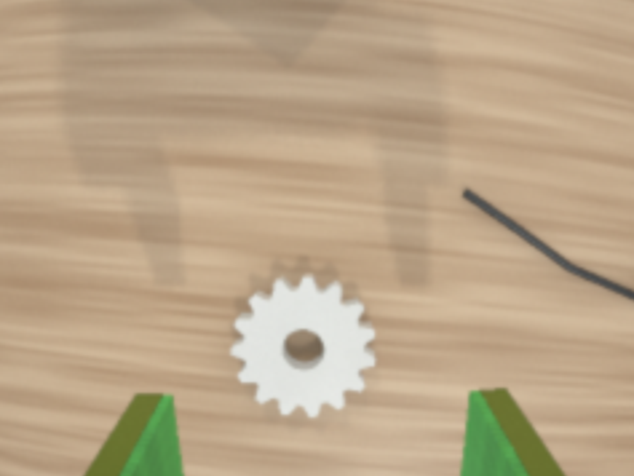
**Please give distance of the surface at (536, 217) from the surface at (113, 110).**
0.132 metres

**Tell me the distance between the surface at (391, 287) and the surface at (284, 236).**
0.035 metres

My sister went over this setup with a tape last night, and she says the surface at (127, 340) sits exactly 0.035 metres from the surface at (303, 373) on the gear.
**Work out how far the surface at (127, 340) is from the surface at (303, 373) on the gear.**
0.035 metres

